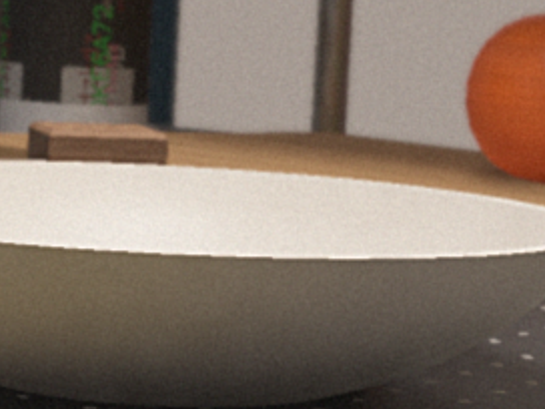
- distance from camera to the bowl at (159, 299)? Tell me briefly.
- 36.5 centimeters or so.
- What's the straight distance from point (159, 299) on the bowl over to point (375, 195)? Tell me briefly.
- Just about 14.1 centimeters.
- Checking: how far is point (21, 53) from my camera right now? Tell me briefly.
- About 99.6 centimeters.
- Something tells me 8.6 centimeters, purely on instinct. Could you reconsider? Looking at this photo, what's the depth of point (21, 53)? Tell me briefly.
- It's roughly 99.6 centimeters from the lens.
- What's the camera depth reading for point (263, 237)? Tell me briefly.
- 50.2 centimeters from the camera.
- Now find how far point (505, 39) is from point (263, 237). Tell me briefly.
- Somewhere around 33 centimeters.
